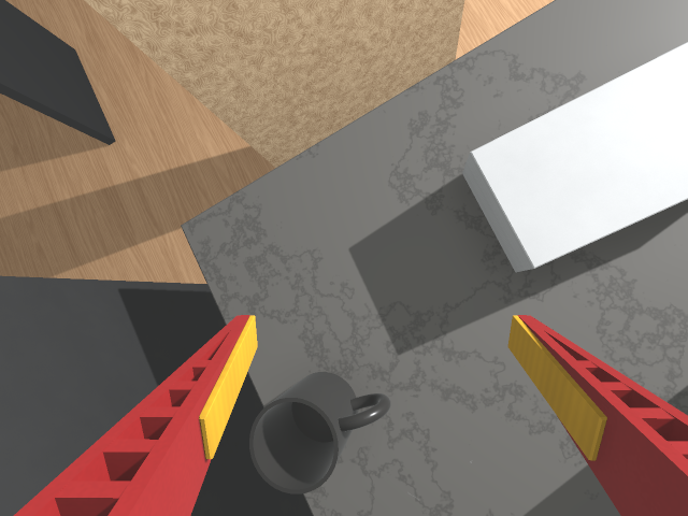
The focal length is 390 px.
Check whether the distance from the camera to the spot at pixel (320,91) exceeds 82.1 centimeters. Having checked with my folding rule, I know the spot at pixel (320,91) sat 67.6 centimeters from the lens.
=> no
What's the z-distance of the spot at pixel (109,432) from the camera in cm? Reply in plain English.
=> The depth is 4.5 centimeters.
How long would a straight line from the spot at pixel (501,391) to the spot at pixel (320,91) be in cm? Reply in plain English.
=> 58.7 centimeters
